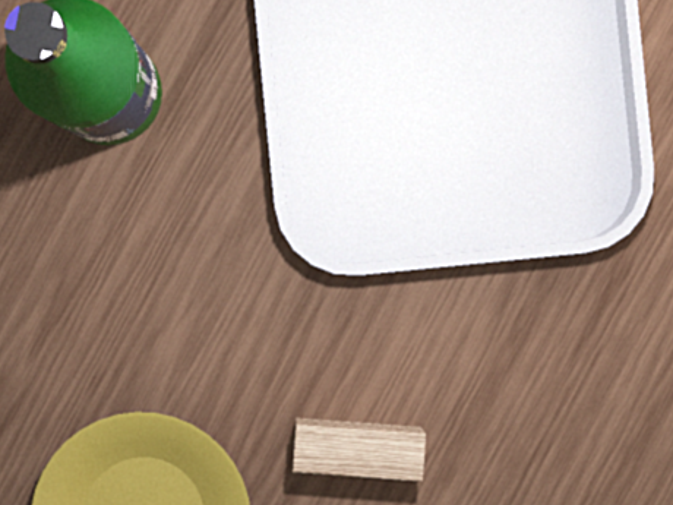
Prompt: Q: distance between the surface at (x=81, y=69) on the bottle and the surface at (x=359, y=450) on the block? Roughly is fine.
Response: 35cm

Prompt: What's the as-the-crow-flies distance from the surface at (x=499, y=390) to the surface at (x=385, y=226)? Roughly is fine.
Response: 14cm

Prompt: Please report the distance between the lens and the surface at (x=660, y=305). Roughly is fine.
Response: 108cm

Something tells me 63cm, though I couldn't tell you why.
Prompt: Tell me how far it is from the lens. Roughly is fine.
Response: 108cm

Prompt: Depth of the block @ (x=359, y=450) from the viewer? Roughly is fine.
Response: 103cm

